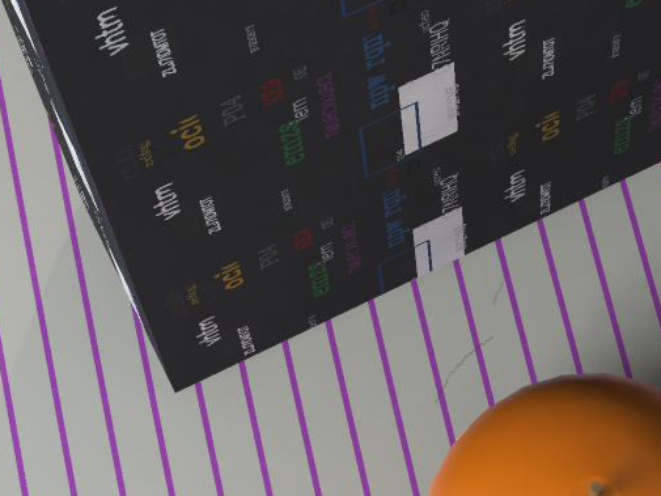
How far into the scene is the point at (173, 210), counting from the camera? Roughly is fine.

0.55m

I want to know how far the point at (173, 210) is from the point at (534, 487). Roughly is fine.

0.1m

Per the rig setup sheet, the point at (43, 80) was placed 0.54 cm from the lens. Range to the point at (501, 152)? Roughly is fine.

0.61m

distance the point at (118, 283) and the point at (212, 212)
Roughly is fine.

0.1m

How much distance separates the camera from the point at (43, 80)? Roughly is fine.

That 0.54 cm doesn't fit this picture. I'd estimate 0.54m.

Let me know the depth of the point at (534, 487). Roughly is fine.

0.56m

